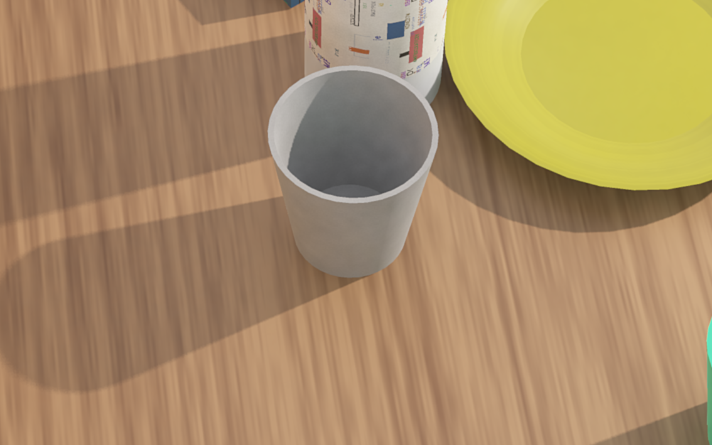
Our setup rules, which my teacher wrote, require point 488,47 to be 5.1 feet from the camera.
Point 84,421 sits 4 feet from the camera.
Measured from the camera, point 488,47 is 4.4 feet away.
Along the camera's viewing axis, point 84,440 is 4 feet out.
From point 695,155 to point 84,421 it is 1.2 feet.
